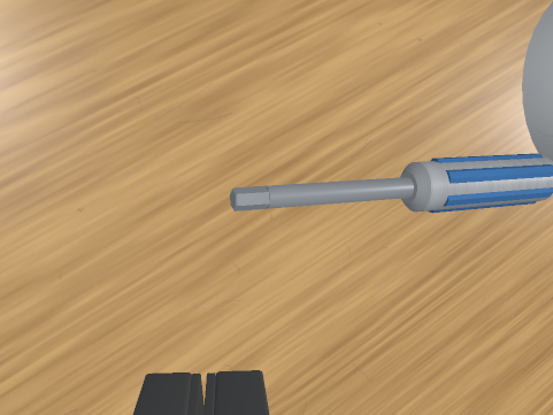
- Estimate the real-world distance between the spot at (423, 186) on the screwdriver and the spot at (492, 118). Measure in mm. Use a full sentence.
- As the crow flies, the spot at (423, 186) on the screwdriver to the spot at (492, 118) is 50 millimetres.
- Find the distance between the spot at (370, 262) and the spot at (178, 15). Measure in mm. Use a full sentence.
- A string stretched from the spot at (370, 262) to the spot at (178, 15) would measure 98 millimetres.
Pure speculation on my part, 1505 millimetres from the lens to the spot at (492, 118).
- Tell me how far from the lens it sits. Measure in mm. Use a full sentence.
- Relative to the camera, the spot at (492, 118) sits at a depth of 196 millimetres.
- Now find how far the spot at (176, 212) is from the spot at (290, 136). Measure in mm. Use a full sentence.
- The vector from the spot at (290, 136) to the spot at (176, 212) has a length of 43 millimetres.
